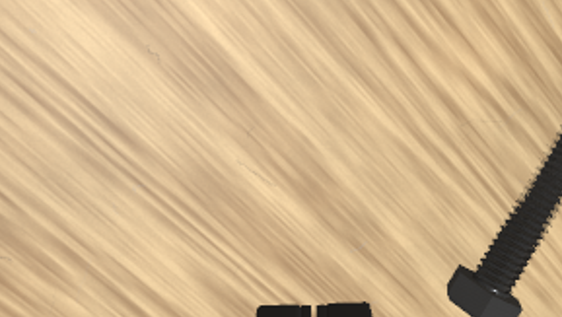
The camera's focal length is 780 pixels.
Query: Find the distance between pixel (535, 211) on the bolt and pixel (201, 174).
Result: 11.8 cm
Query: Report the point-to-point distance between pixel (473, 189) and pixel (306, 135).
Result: 7 cm
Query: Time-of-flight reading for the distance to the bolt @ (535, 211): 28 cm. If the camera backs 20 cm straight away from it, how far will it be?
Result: 48 cm
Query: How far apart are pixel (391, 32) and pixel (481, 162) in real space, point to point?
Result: 6.3 cm
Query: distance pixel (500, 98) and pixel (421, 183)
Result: 4.3 cm
